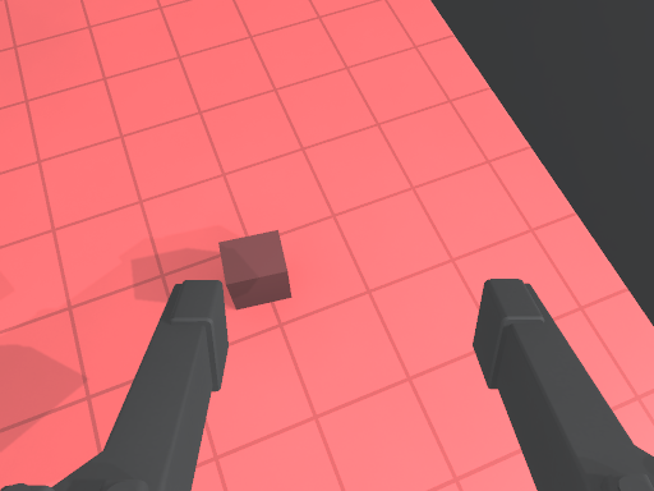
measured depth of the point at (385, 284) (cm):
25.2
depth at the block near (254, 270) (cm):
22.3
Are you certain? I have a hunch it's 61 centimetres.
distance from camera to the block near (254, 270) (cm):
22.3
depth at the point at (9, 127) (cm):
29
